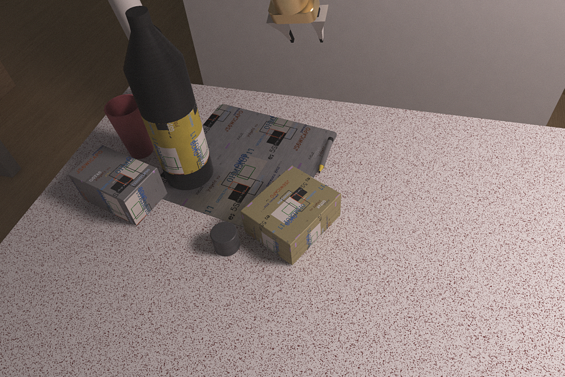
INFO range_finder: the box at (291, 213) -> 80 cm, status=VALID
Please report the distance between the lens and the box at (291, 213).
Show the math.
Depth = 80.0 cm, as given
No estimate is needed, so the answer is 80.0 cm.
